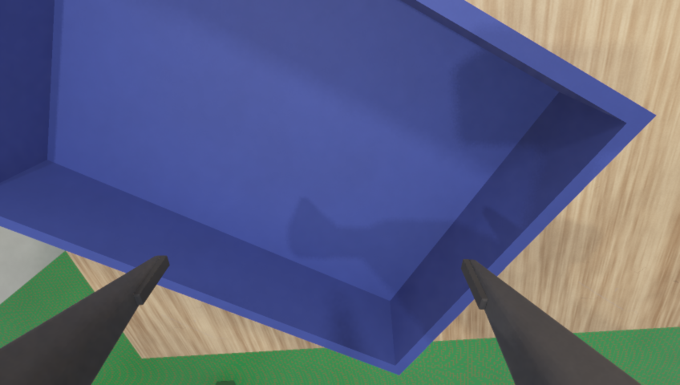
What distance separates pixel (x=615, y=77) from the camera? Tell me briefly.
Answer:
Roughly 18.9cm.
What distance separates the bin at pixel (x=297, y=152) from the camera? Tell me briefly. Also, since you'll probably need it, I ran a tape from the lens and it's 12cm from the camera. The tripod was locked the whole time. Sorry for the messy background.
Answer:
12cm.
